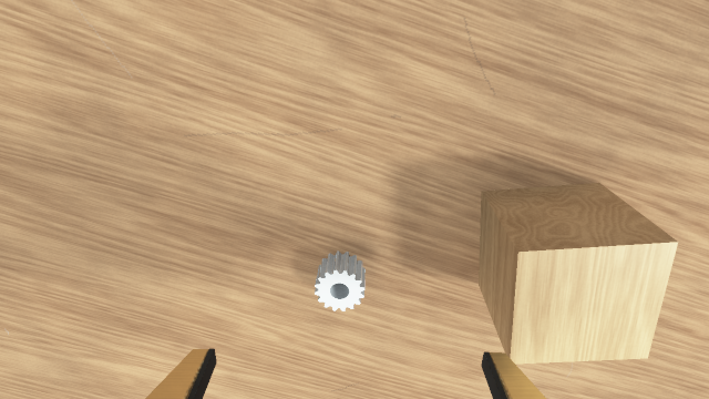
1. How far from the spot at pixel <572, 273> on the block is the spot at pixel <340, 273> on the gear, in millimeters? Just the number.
81
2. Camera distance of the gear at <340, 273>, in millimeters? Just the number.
161
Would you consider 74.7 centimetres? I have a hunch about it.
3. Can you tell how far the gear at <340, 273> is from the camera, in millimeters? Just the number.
161
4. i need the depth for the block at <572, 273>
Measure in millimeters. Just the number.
122
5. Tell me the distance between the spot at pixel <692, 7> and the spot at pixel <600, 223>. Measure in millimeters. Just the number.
75
